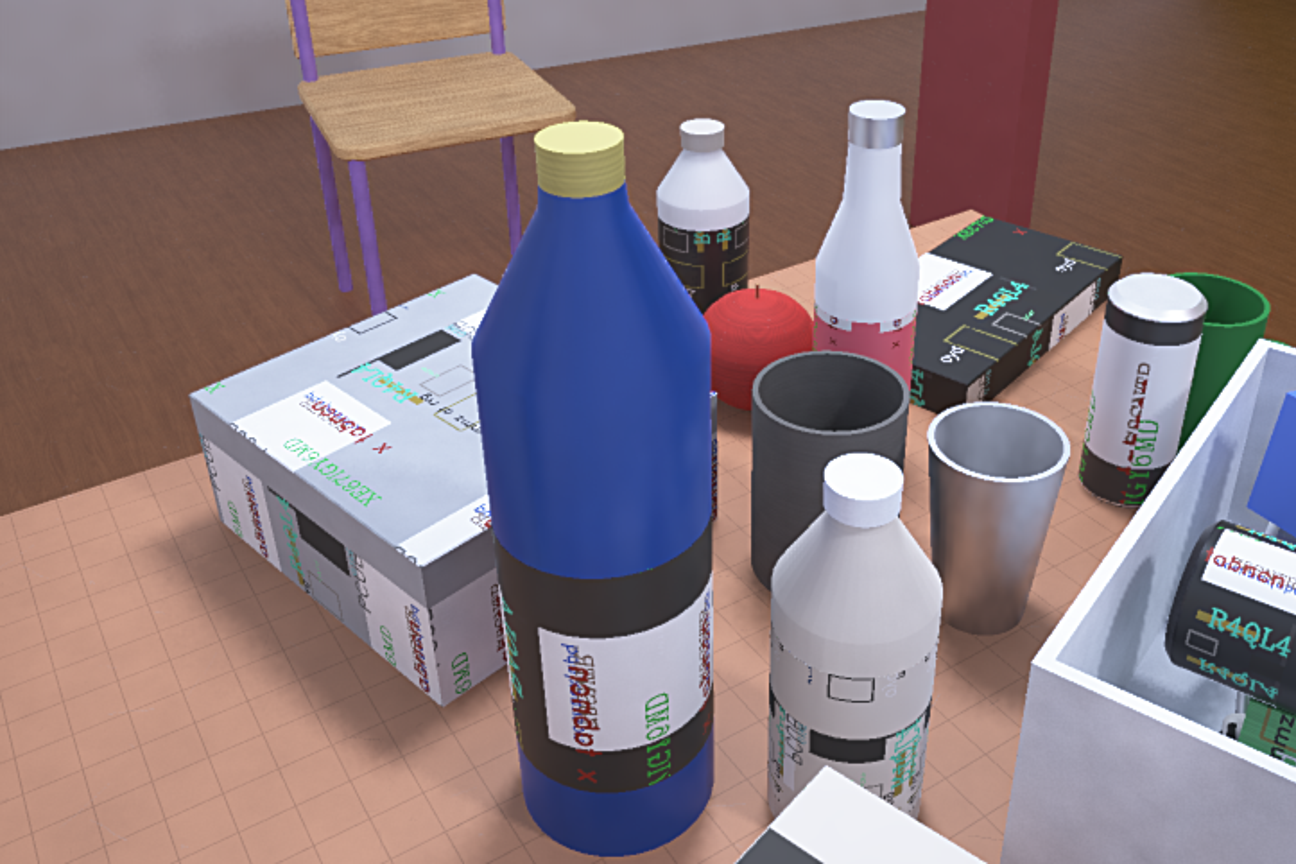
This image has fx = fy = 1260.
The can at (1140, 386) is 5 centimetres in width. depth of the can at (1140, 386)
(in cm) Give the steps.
True span = 5.0 cm (your figure)
Opposite edges: (1095, 383), (1187, 398)
Span in the image = sqrt((1187 - 1095)^2 + (398 - 383)^2) = 93 px
Depth = focal length * true span / span in the image = 1260 * 5.0 / 93 = 67.7 cm
